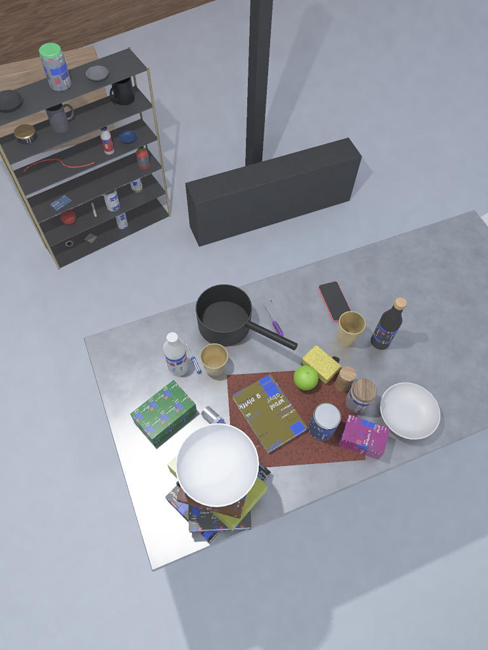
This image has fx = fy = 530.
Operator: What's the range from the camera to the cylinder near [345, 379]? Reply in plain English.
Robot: Depth: 1.49m.
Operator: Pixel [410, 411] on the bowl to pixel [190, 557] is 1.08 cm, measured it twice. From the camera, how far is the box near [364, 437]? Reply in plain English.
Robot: Looks like 1.44m.
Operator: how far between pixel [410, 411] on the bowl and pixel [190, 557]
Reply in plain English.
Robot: It looks closer to 1.08m, so I'd double-check that 1.08 cm.
